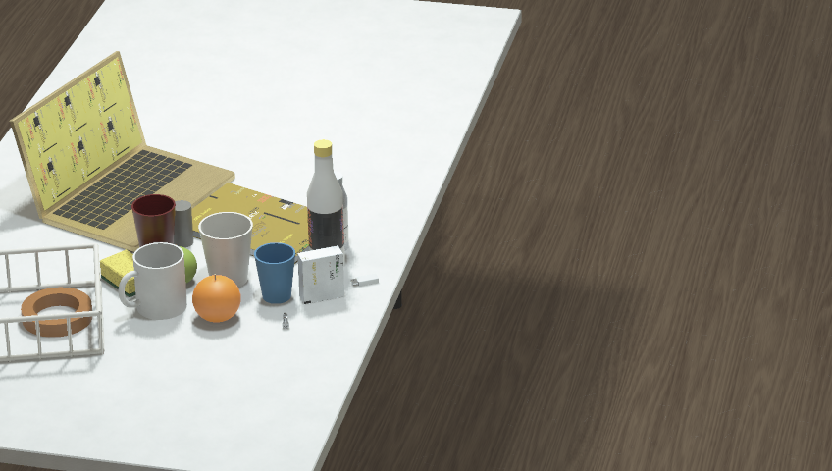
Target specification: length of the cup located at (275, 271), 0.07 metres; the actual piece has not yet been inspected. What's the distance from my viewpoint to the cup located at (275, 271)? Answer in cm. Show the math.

True span ≈ 10.1 cm
Endpoints: (274, 242), (274, 303)
Apparent span = 303 − 242 = 61 px
Focal length ≈ 2830 px
Depth = focal length × true span / apparent span = 2830 × 10.1 / 61 = 468.6 cm
